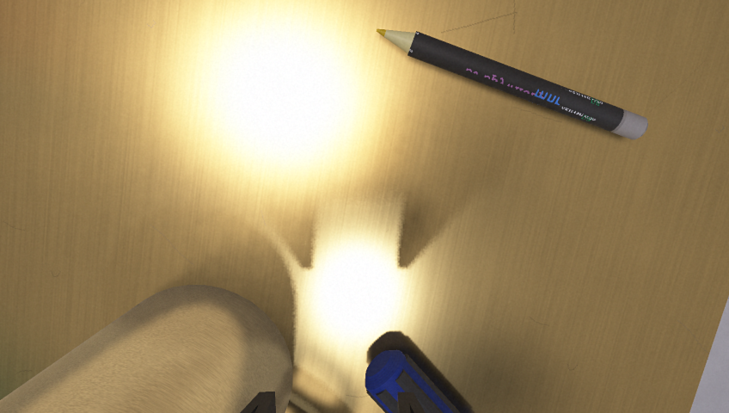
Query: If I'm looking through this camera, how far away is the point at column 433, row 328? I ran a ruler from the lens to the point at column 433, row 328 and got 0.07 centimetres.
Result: That 0.07 centimetres doesn't fit this picture. I'd estimate 15.8 centimetres.
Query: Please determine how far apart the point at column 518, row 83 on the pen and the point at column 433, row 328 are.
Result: 9.1 centimetres
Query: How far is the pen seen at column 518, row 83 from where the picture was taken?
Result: 13.6 centimetres
